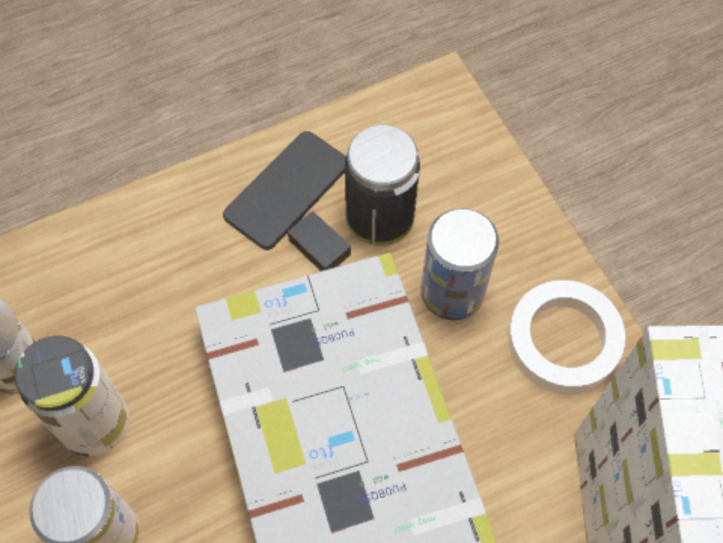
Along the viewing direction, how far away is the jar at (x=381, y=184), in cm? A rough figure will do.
93

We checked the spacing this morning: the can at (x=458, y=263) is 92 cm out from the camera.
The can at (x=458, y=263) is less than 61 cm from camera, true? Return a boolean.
False

